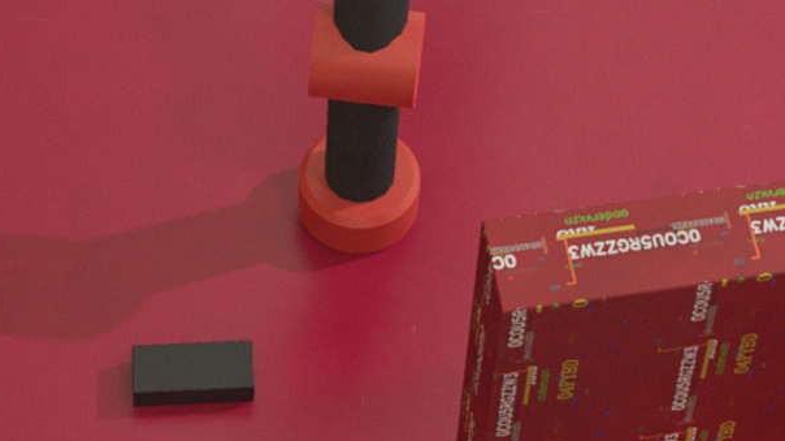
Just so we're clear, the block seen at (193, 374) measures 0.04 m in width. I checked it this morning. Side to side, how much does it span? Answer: 0.04 m wide.
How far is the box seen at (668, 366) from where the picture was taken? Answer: It's 1.98 m away.
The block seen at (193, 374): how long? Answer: 0.08 m.
